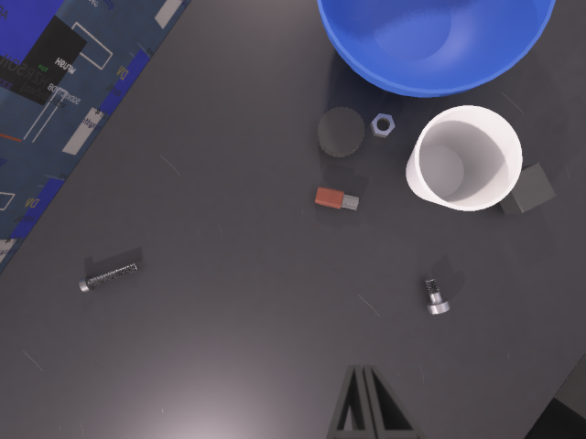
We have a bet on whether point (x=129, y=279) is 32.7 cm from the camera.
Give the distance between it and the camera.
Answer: Approx. 39.6 cm.
